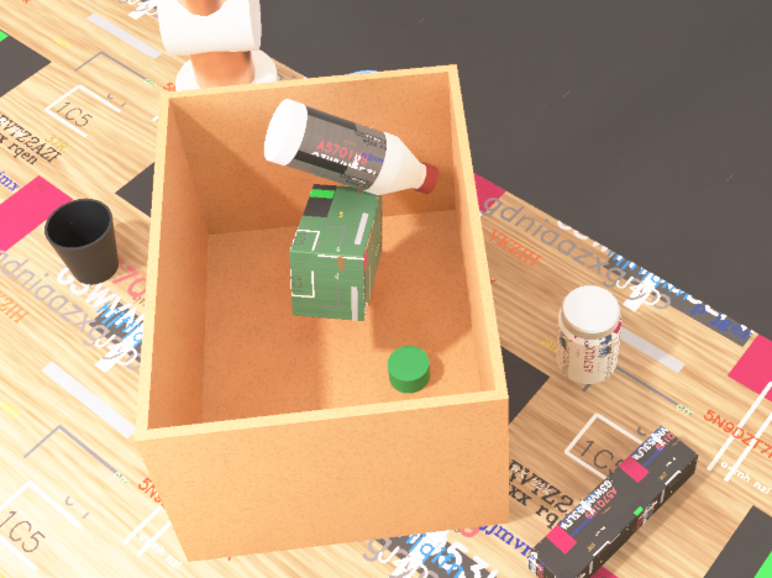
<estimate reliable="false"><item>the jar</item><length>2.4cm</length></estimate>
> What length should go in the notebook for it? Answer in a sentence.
Along its longest axis, the jar measures 10.3cm.
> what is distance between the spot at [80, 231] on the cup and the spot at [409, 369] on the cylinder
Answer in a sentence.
As the crow flies, the spot at [80, 231] on the cup to the spot at [409, 369] on the cylinder is 41.1cm.
